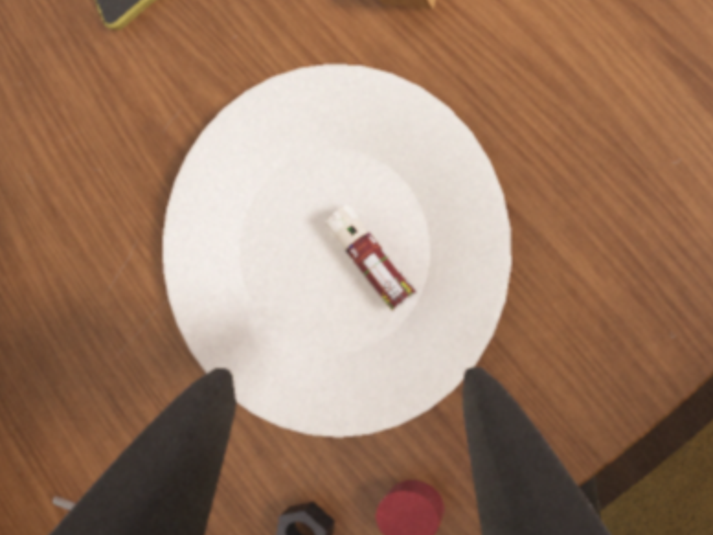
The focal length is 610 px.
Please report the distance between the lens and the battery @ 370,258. 26.4cm.
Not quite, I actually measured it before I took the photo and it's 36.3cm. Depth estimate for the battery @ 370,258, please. 36.3cm.
